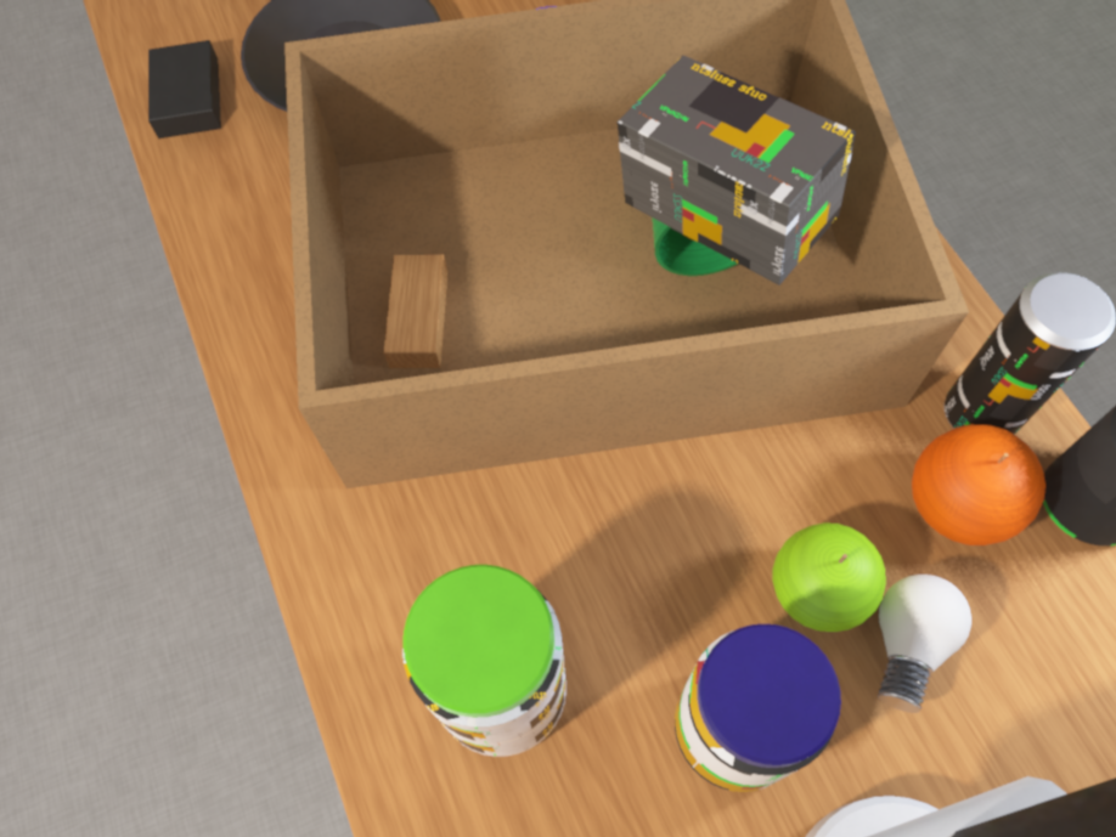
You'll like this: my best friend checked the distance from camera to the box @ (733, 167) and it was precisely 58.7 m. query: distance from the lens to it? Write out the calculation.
58.7 m can't be right, so I'll go by the picture.
Real span ≈ 14.9 cm
Opposite edges: (630, 108), (836, 218)
Span in pixels = √((836 − 630)² + (218 − 108)²) = 234 px
Focal length ≈ 930 px
Distance from the camera = focal length × real span / span in pixels = 930 × 14.9 / 234 = 59.2 cm
